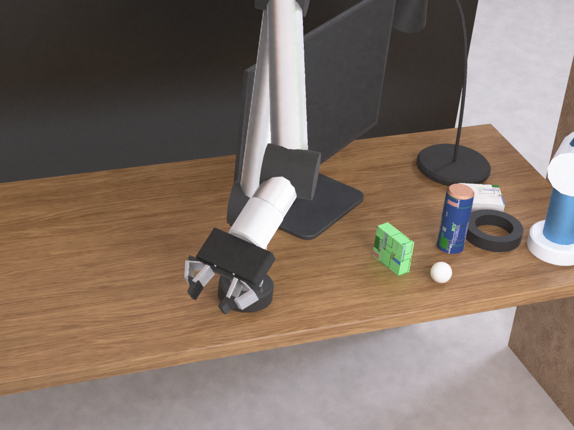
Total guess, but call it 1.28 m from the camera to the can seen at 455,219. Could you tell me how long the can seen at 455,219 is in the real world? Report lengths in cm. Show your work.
Distance from the camera ≈ 289.9 cm
Opposite edges: (448, 254), (462, 184)
Size in the image = sqrt((462 - 448)^2 + (254 - 184)^2) = 71 px
Focal length ≈ 1520 px
Actual size = distance from the camera * size in the image / focal length = 289.9 * 71 / 1520 = 13.5 cm
